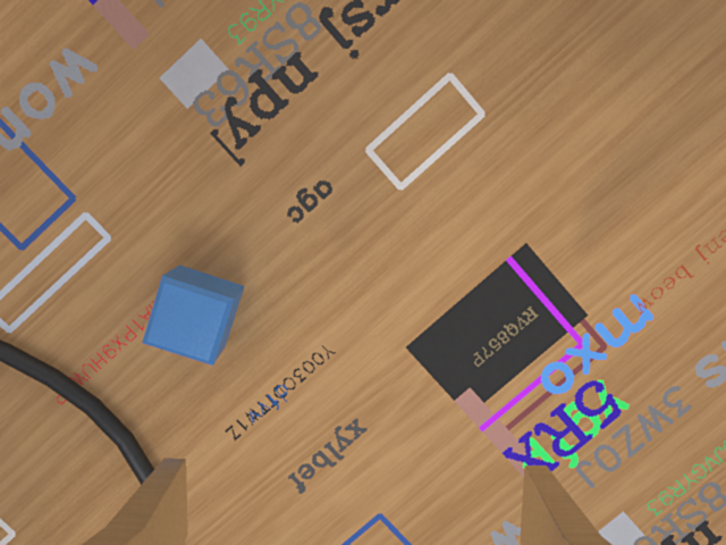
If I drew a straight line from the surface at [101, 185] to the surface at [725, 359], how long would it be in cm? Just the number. 20.9
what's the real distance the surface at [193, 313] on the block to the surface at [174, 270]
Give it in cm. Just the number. 1.8
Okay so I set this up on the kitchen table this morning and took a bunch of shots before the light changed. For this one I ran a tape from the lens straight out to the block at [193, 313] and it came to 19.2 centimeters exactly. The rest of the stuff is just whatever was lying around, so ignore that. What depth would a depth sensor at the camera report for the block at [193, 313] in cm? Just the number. 19.2
